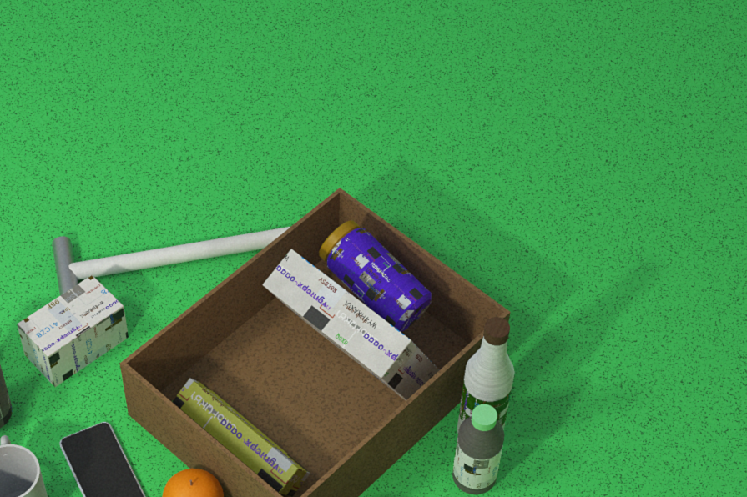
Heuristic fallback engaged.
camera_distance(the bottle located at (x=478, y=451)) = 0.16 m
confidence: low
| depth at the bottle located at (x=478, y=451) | 1.93 m. |
